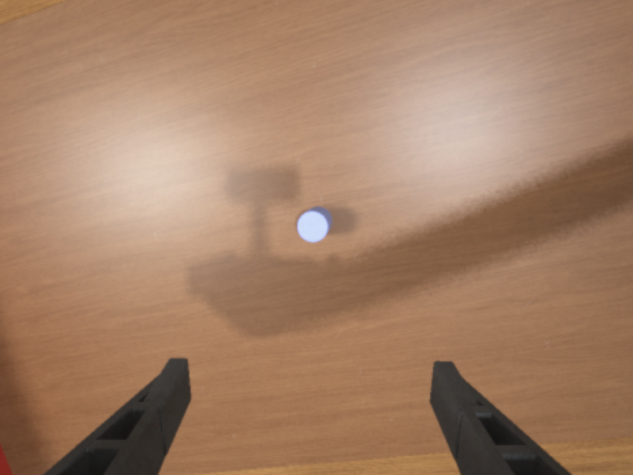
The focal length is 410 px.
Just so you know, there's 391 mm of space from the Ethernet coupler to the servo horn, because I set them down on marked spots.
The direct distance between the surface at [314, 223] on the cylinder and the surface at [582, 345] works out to 301 mm.
